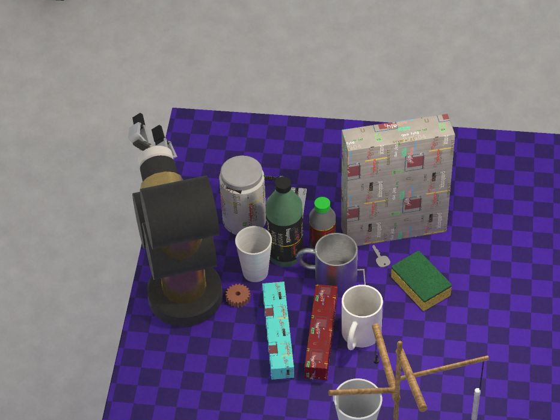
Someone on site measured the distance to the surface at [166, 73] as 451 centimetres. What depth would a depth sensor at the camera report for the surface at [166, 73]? That's 451 centimetres.
